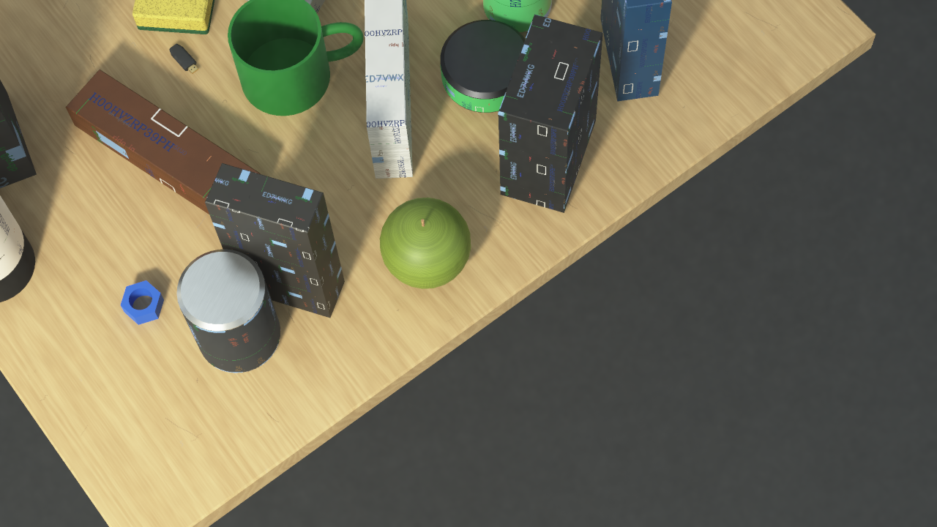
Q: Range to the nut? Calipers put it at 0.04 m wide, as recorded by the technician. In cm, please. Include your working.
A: Actual size = 4.0 cm (as stated)
Edge pixels: (122, 308), (161, 296)
Size in pixels = √((161 - 122)² + (308 - 296)²) = 41 px
Focal length ≈ 1740 px
Distance from the camera = focal length × actual size / size in pixels = 1740 × 4.0 / 41 = 169.8 cm
